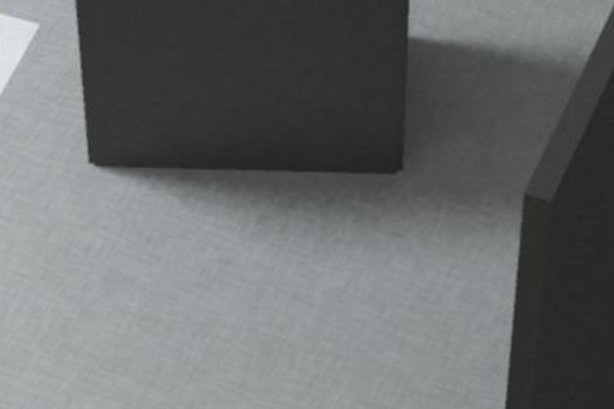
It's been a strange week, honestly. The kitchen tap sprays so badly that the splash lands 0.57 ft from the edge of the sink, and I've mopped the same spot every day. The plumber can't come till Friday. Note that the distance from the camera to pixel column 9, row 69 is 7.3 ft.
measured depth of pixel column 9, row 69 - 7.3 ft
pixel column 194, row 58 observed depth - 6.8 ft
